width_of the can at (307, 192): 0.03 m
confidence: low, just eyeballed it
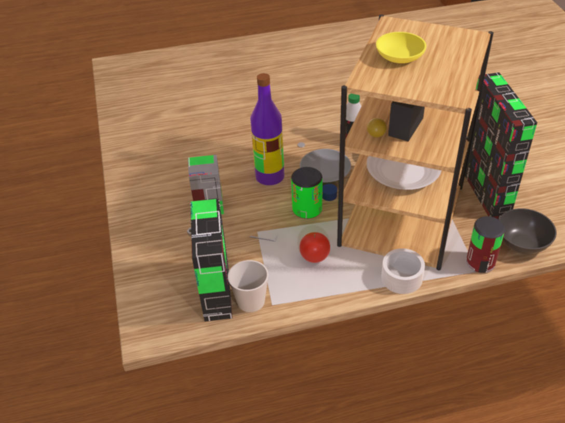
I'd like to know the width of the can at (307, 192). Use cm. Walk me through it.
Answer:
Depth ≈ 162.2 cm
Endpoints: (292, 192), (322, 192)
Size in pixels = 322 - 292 = 30 px
Focal length ≈ 690 px
Real size = depth · size in pixels / focal length = 162.2 · 30 / 690 = 7.1 cm
